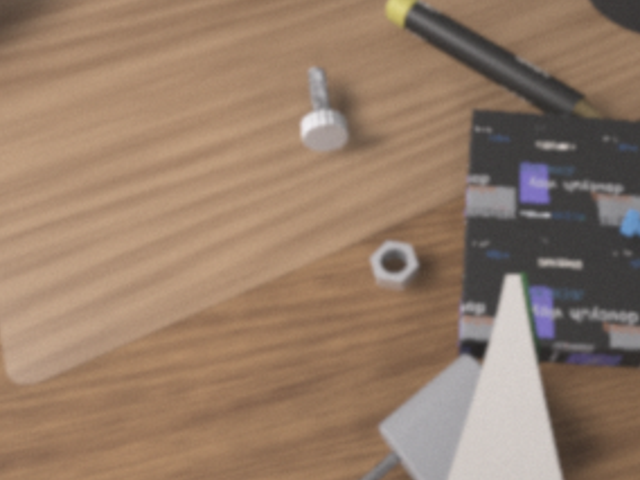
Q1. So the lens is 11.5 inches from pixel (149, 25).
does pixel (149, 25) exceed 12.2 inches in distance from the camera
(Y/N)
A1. N

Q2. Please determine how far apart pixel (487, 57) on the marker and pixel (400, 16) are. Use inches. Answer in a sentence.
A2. The Euclidean distance from pixel (487, 57) on the marker to pixel (400, 16) measures 1.9 inches.

